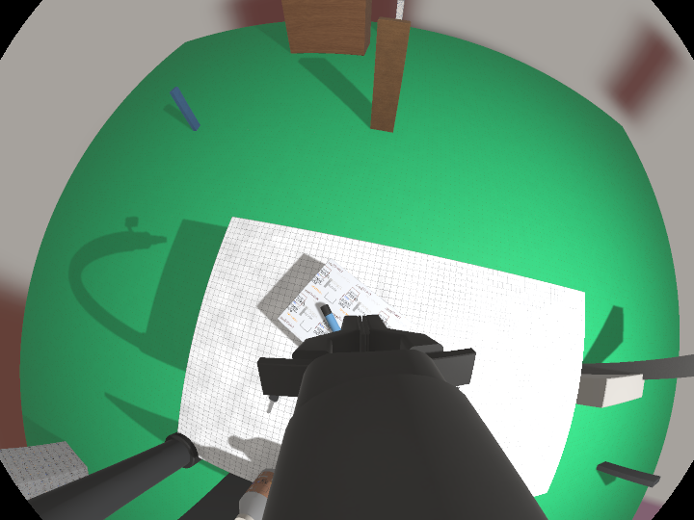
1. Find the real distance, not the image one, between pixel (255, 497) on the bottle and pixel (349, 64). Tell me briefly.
The distance is about 306.8 cm.
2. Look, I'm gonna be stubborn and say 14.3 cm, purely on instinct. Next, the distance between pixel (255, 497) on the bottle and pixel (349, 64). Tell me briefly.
306.8 cm
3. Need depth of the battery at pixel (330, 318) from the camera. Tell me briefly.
Its depth is about 39.7 cm.
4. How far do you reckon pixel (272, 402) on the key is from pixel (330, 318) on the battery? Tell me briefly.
Around 22.1 cm, point to point.
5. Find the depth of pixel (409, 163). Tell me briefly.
The camera is 160.2 cm from pixel (409, 163).
